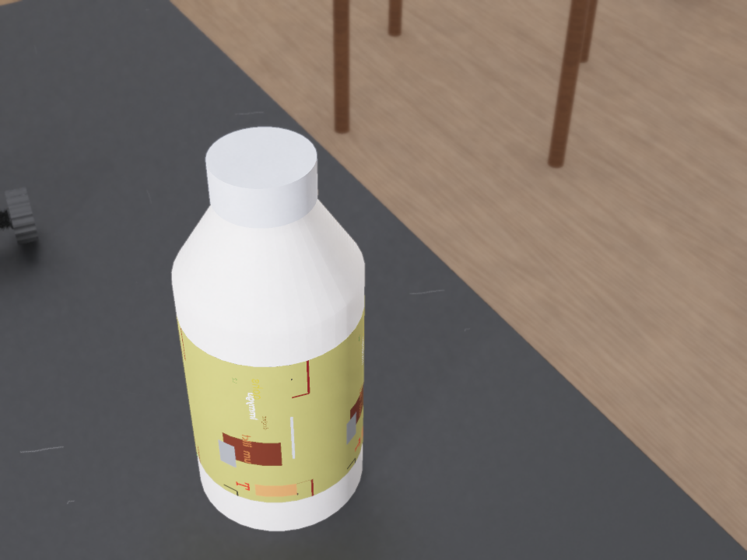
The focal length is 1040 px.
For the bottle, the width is 5 cm.
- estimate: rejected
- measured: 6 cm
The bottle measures 6 cm across.
